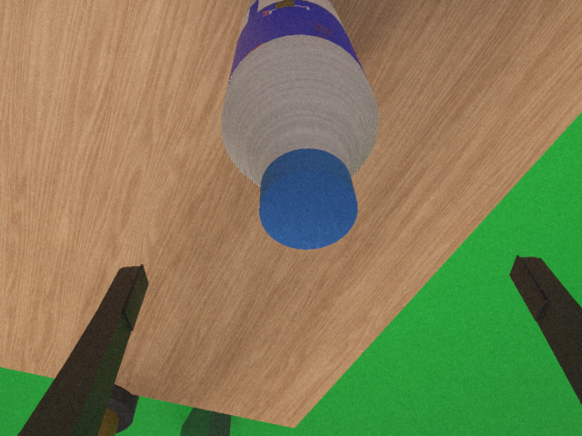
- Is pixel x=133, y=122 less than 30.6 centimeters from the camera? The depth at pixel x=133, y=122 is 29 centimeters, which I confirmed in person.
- yes
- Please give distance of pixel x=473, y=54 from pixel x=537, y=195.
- 107.7 centimeters
